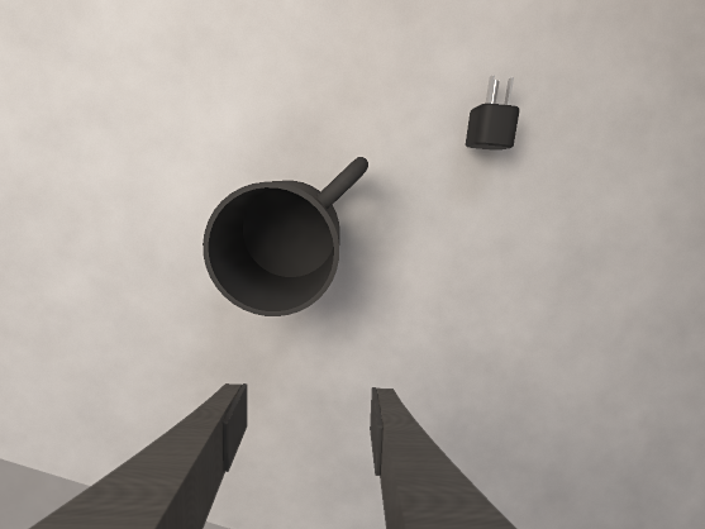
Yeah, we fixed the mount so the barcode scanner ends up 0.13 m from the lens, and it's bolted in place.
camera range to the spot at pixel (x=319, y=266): 0.336 m
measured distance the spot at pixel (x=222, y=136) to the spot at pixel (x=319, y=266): 0.118 m
